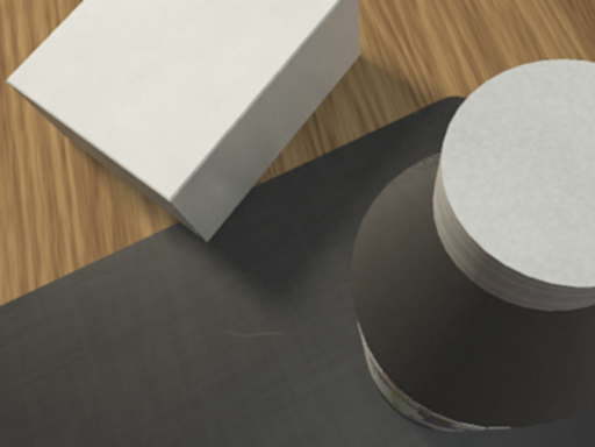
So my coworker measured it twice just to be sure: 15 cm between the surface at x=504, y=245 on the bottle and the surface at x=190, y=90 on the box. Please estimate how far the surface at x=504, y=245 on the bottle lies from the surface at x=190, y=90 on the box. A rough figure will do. 15 cm
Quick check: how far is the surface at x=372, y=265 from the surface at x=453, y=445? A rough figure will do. 11 cm
